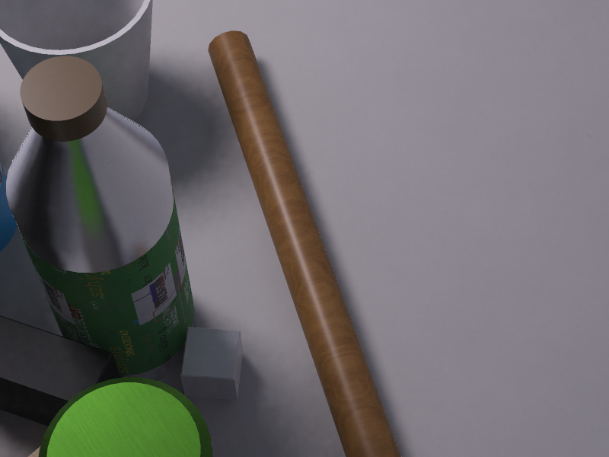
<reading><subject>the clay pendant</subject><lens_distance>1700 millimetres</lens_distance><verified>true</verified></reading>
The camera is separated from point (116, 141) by 455 millimetres.
